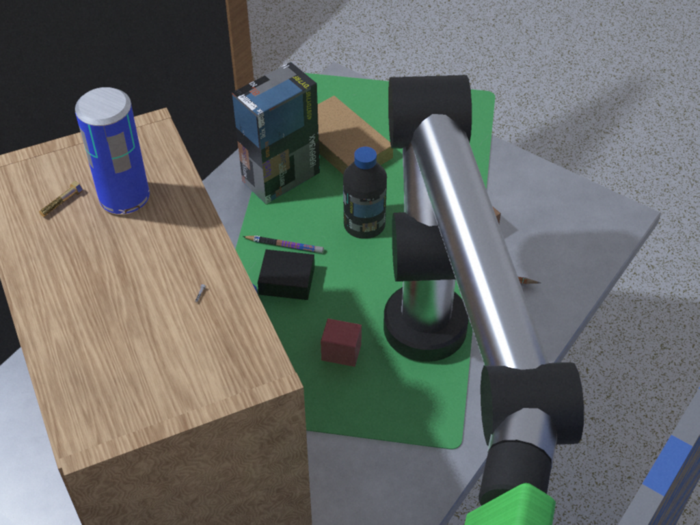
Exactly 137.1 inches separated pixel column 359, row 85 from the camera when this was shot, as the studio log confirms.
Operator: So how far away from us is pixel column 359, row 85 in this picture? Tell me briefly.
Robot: Along the camera's viewing axis, pixel column 359, row 85 is 137.1 inches out.
